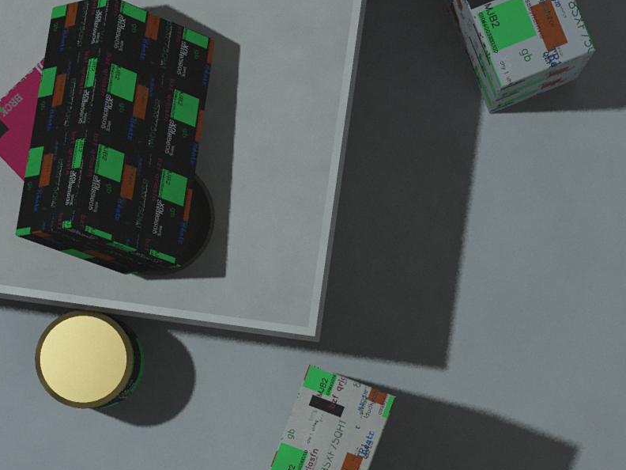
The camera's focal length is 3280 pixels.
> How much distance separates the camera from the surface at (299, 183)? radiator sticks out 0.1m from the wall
2.33m.
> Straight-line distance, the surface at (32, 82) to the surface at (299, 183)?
0.2m.
